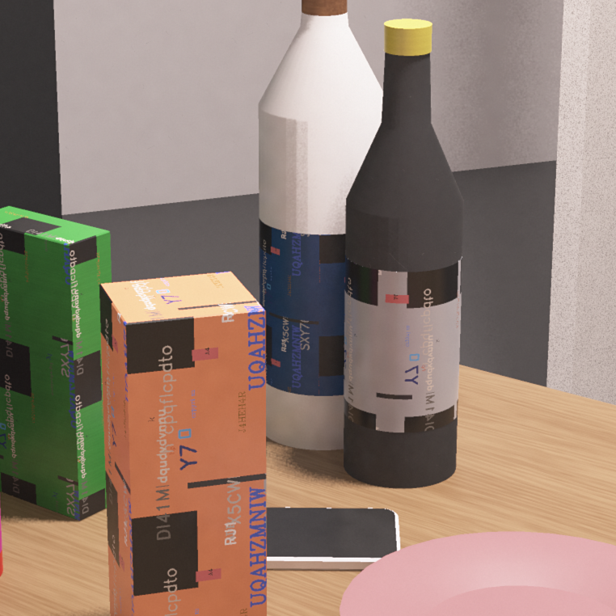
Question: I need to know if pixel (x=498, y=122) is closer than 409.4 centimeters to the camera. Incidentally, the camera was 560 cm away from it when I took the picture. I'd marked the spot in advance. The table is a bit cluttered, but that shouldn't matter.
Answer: no

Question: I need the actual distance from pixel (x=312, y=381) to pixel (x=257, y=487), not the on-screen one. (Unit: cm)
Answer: 35.7 centimeters

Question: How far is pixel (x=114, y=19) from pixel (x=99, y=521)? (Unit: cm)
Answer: 365 centimeters

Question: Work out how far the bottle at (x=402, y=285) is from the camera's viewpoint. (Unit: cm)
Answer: 156.7 centimeters

